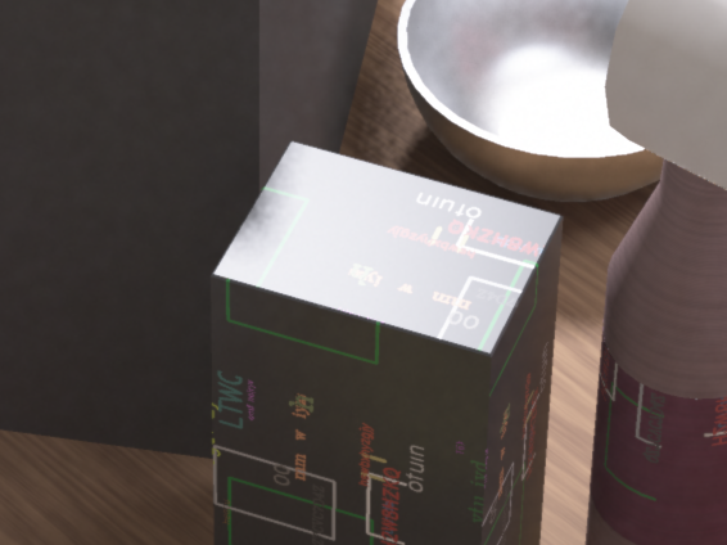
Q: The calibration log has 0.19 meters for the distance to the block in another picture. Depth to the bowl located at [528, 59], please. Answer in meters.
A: Roughly 1.59 meters.
